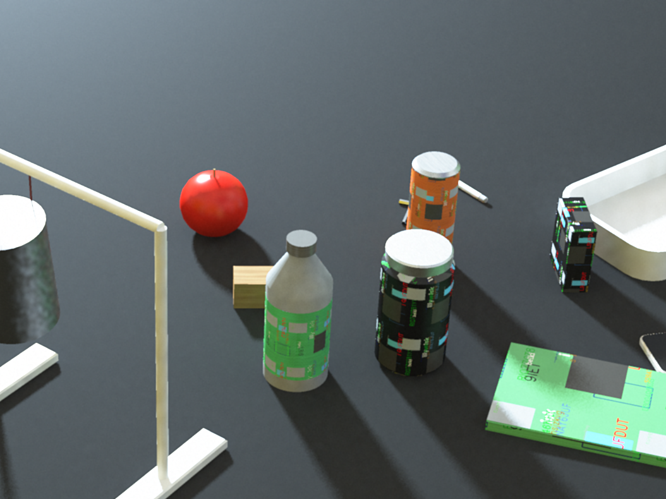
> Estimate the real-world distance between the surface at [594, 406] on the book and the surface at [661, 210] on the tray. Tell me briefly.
Just about 0.42 meters.
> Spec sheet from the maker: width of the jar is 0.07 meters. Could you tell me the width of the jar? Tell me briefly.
0.07 meters
